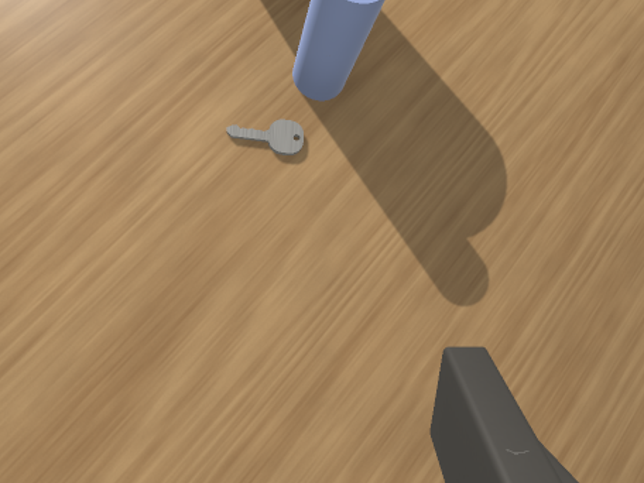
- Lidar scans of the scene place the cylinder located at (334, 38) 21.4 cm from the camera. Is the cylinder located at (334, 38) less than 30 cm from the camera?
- Yes.
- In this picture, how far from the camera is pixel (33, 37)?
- Depth: 24.2 cm.
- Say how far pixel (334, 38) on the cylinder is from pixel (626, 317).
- I get 24.4 cm.
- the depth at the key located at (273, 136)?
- Depth: 25.6 cm.
